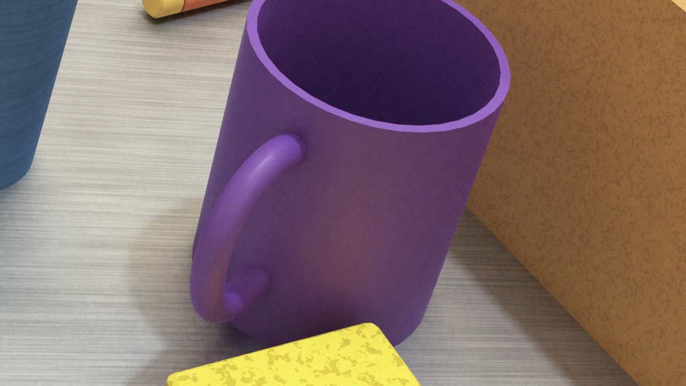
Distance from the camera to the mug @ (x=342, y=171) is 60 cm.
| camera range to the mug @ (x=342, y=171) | 60 cm. |
